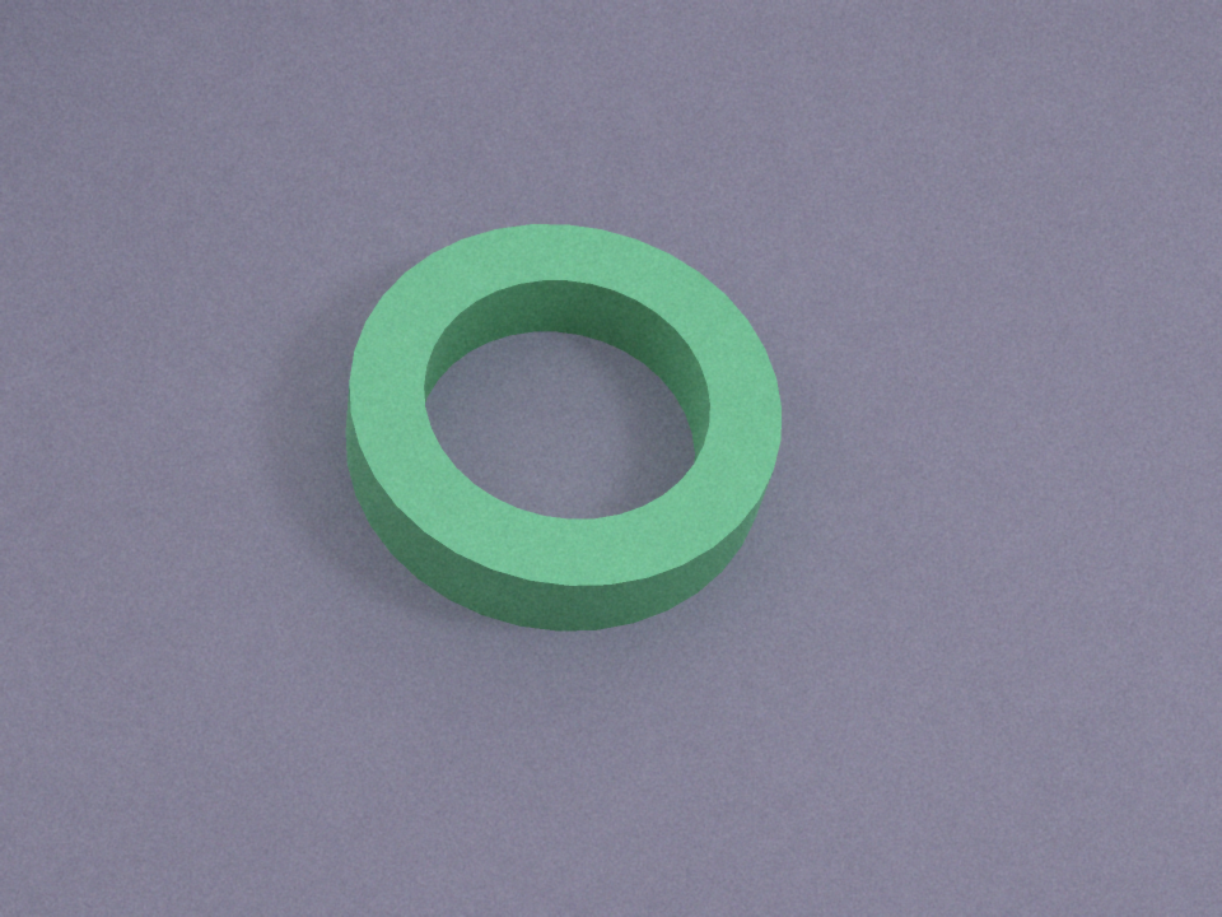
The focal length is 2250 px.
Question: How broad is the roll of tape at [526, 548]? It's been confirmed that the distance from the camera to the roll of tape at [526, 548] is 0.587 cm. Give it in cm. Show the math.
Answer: 0.587 cm can't be right, so I'll go by the picture.
Distance from the camera ≈ 58.7 cm
Edges: (352, 368), (767, 486)
Size in pixels = √((767 - 352)² + (486 - 368)²) = 431 px
Physical size = distance from the camera · size in pixels / focal length = 58.7 · 431 / 2250 = 11.2 cm
